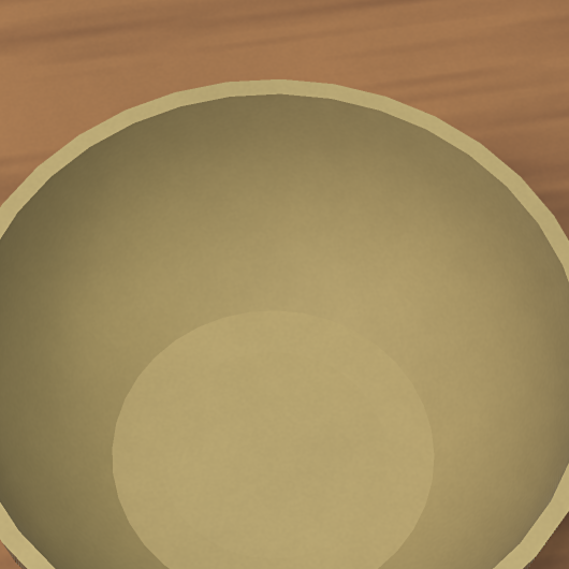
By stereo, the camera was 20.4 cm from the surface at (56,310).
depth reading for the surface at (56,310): 20.4 cm
